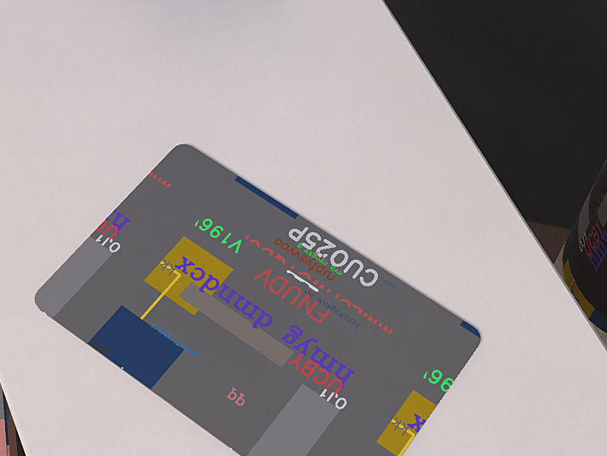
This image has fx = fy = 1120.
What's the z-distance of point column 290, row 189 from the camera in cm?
Measured from the camera, point column 290, row 189 is 26.5 centimetres away.
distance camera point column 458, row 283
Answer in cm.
The range from the camera to point column 458, row 283 is 25.4 centimetres.
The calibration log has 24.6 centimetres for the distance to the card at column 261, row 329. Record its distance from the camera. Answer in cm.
The range from the camera to the card at column 261, row 329 is 24.6 centimetres.
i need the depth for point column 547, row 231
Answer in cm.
The distance from the camera to point column 547, row 231 is 57.2 centimetres.
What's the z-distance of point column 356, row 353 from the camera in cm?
Point column 356, row 353 has a depth from the camera of 24.4 centimetres.
